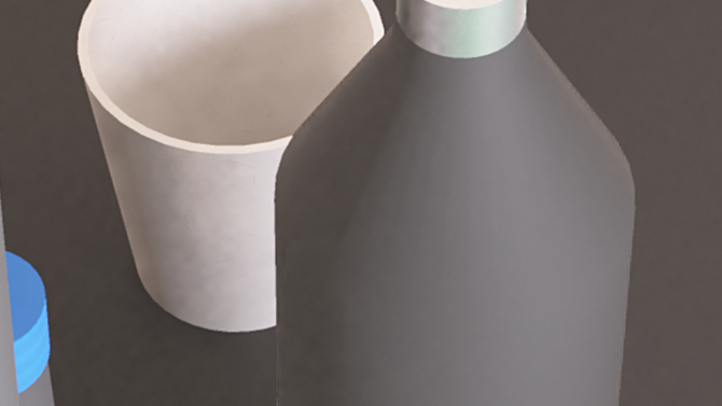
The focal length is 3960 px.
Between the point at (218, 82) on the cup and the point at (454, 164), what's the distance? 33.8 cm
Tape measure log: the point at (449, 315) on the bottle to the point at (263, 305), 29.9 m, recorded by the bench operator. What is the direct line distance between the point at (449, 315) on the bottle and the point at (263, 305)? It looks closer to 29.9 cm, so I'd double-check that 29.9 m.
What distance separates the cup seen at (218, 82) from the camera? 125 cm
